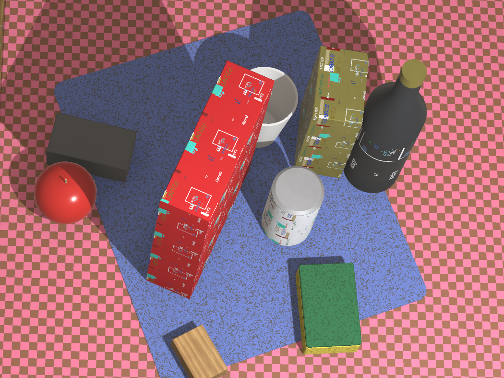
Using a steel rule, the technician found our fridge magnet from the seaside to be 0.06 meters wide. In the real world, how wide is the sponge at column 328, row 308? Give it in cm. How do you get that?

Depth: about 234.1 cm
Endpoints: (299, 311), (357, 305)
Size in the image = sqrt((357 - 299)^2 + (311 - 305)^2) = 58 px
Focal length: about 1860 px
True size = depth * size in the image / focal length = 234.1 * 58 / 1860 = 7.3 cm
